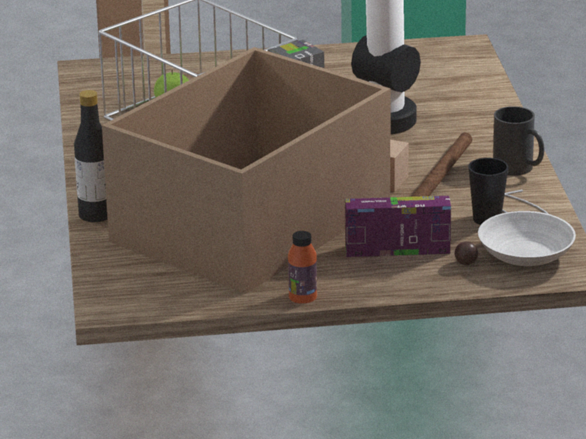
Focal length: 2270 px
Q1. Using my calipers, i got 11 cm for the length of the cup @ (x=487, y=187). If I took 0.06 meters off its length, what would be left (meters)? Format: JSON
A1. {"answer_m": 0.05}

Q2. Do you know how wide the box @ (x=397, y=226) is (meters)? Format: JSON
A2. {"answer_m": 0.1}

